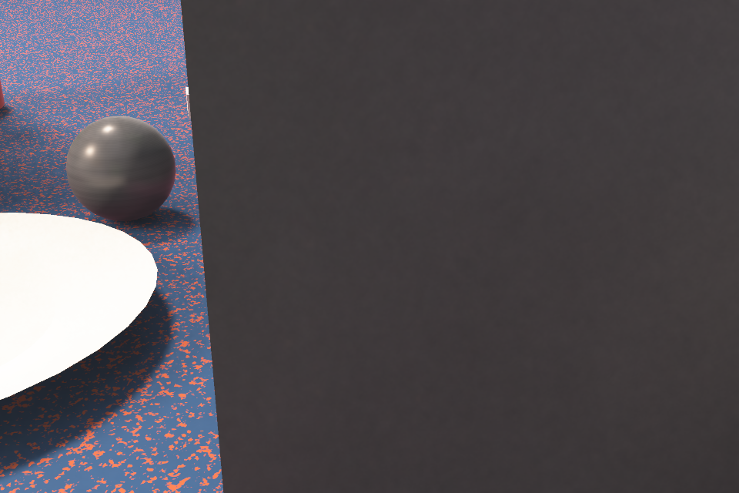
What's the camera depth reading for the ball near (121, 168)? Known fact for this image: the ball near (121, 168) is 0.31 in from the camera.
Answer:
I think there's been a mix-up: it looks like 13.4 in, not 0.31 in.
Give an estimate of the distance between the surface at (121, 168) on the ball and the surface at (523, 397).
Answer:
9.2 in
